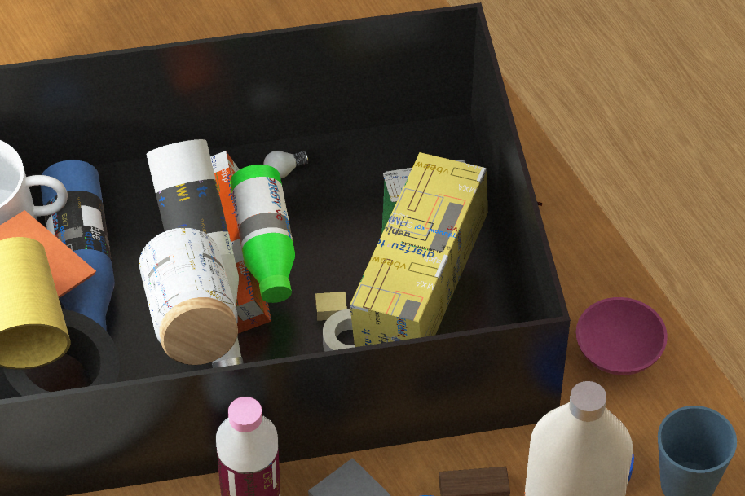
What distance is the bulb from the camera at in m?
It's roughly 2.51m from the lens.
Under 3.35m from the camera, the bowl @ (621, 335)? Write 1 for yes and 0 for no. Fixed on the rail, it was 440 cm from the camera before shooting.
0
